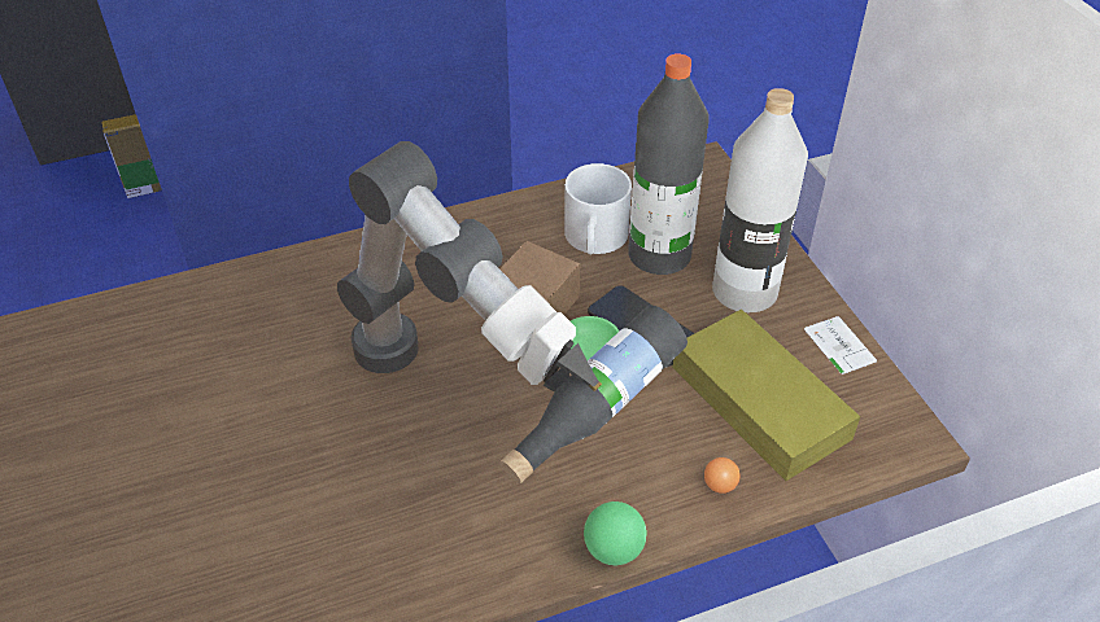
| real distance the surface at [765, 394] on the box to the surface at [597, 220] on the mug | 35 cm |
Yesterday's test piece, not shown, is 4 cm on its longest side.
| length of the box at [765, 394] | 21 cm |
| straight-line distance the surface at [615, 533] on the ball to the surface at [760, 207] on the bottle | 44 cm |
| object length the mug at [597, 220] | 13 cm |
